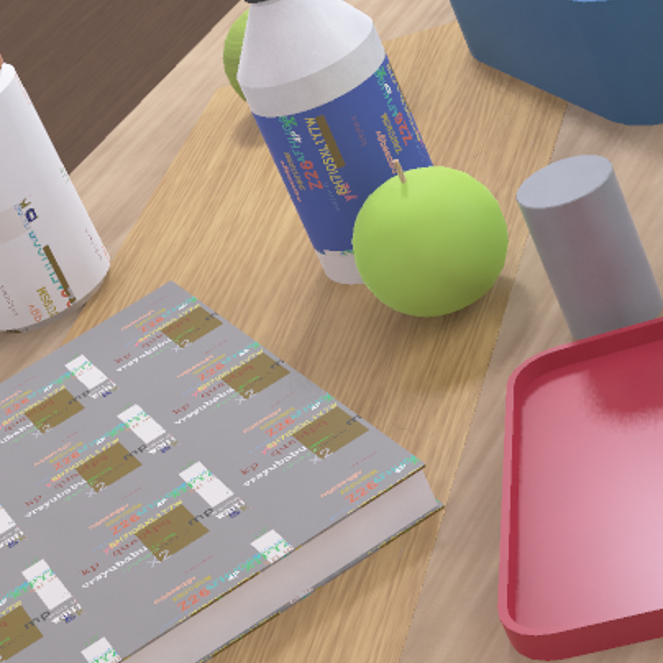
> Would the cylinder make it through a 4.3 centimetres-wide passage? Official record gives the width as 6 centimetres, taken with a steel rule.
Nope.
